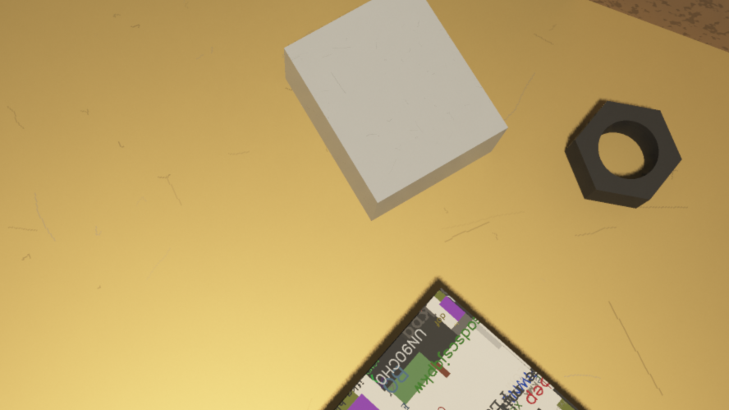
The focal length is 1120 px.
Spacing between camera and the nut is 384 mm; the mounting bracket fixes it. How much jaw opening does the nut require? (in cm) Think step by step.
Distance from the camera ~ 38.4 cm (from the question)
Edges: (586, 125), (660, 186)
Size in pixels = sqrt((660 - 586)**2 + (186 - 125)**2) = 96 px
True size = distance from the camera * size in pixels / focal length = 38.4 * 96 / 1120 = 3.3 cm
